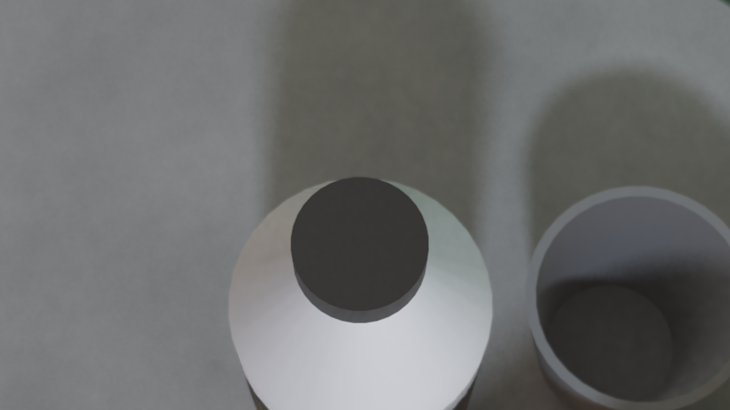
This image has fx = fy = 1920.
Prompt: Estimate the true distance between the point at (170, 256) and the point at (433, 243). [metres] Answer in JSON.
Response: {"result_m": 0.194}

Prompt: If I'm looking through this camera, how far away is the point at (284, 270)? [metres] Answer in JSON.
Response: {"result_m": 0.446}

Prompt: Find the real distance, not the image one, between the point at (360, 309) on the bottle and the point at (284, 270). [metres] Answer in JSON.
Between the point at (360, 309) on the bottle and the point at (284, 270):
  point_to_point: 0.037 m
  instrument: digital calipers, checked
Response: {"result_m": 0.037}

